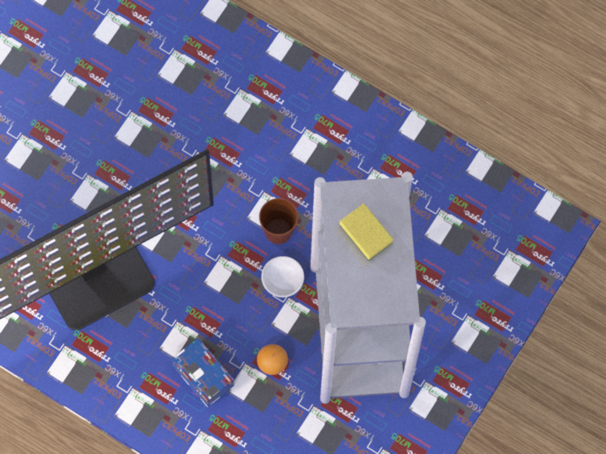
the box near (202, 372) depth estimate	530 cm
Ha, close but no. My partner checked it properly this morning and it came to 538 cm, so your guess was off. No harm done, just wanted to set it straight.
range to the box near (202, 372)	538 cm
